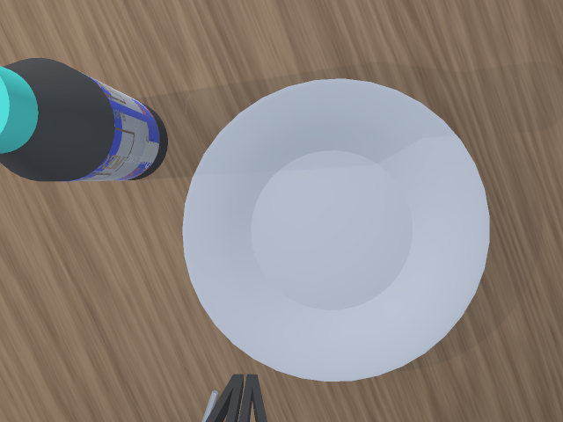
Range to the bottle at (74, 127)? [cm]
roughly 14 cm
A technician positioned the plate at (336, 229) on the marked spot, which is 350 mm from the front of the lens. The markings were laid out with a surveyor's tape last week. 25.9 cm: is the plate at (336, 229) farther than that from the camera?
yep
